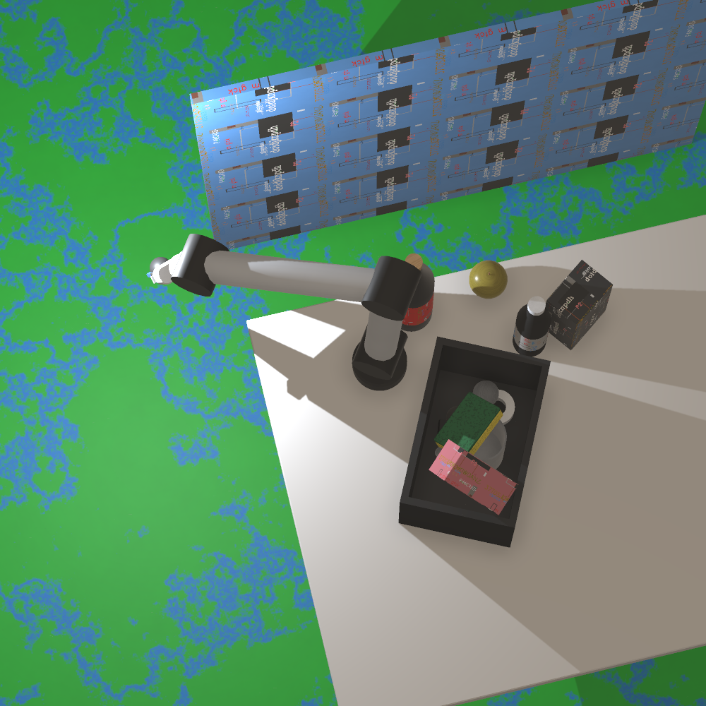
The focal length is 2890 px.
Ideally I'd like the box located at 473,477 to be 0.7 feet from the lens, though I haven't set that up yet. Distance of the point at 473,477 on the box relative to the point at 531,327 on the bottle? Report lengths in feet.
1
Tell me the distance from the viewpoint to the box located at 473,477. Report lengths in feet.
16
